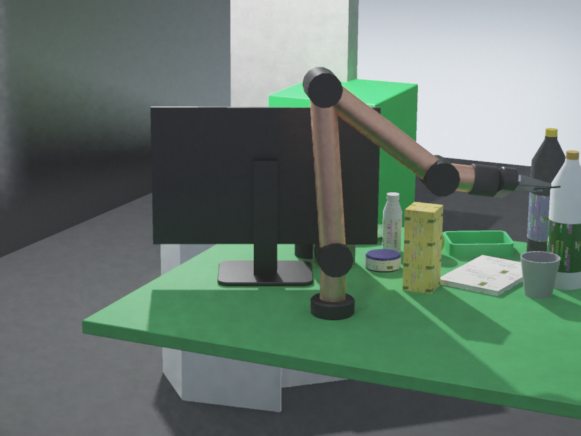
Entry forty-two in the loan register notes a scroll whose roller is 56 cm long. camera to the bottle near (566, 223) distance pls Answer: 315 cm
